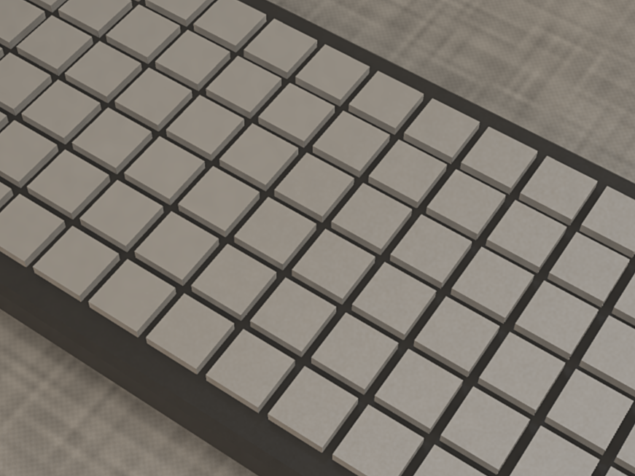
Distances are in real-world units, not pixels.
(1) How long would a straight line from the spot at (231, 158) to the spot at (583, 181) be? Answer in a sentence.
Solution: The vector from the spot at (231, 158) to the spot at (583, 181) has a length of 9.9 cm.
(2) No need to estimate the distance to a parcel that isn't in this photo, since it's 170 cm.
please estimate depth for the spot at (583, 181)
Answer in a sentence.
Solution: The distance from the camera to the spot at (583, 181) is 33.6 cm.
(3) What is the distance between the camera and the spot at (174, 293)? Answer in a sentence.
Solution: Seen from the camera, the spot at (174, 293) lies at a depth of 31.6 cm.
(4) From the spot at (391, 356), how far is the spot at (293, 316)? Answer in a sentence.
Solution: The 3D distance between the spot at (391, 356) and the spot at (293, 316) comes to 2.7 cm.
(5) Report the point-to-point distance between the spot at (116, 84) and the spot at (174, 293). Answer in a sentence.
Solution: Measured point to point, the spot at (116, 84) and the spot at (174, 293) are 7.4 cm apart.
